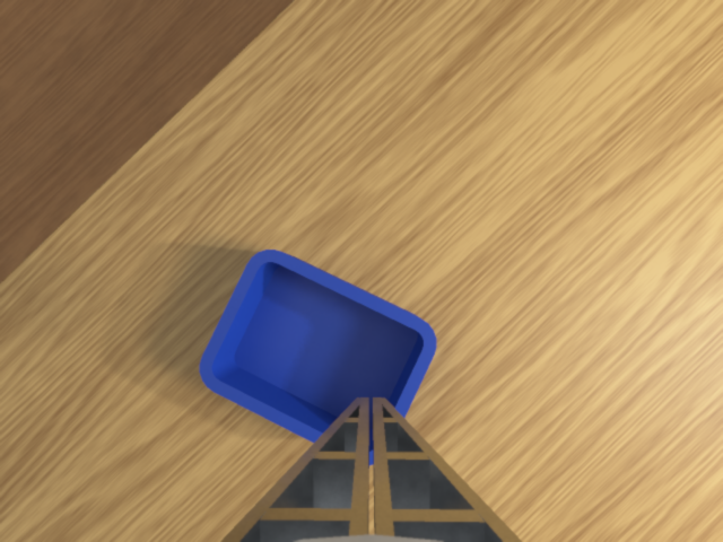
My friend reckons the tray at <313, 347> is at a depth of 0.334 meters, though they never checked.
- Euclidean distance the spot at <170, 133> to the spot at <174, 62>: 0.825 meters
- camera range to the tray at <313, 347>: 0.273 meters
